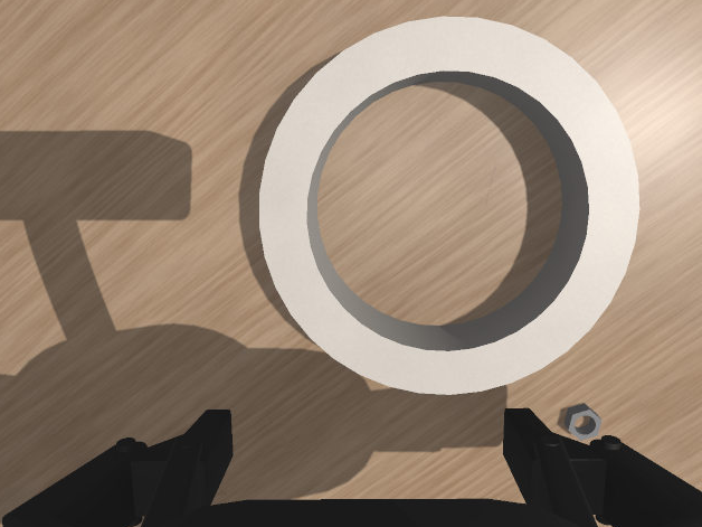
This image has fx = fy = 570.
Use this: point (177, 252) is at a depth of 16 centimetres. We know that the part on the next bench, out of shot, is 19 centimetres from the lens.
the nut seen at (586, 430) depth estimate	16 centimetres
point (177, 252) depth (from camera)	16 centimetres
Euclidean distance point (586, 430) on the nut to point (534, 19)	11 centimetres
